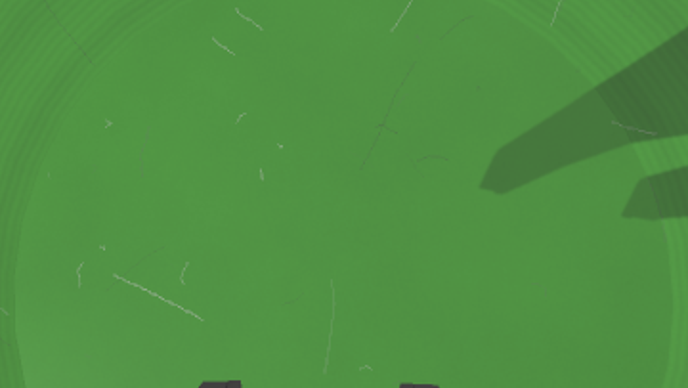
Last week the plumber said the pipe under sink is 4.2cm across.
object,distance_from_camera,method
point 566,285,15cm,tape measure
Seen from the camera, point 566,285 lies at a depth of 15cm.
